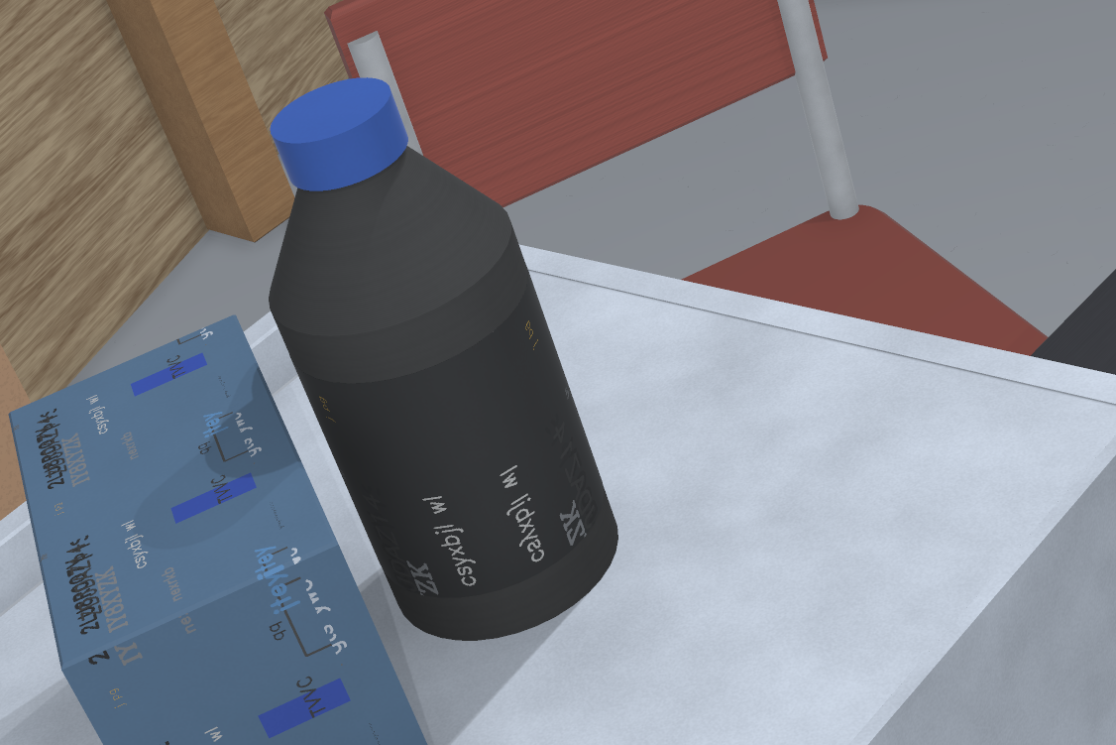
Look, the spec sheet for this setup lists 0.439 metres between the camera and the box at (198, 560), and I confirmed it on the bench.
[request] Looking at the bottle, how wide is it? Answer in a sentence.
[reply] Measured across, the bottle comes to 0.059 metres.
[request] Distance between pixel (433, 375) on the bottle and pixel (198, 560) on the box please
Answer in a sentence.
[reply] In the real scene, pixel (433, 375) on the bottle and pixel (198, 560) on the box are separated by 0.069 metres, point to point.
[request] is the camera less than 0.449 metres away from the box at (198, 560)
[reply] yes
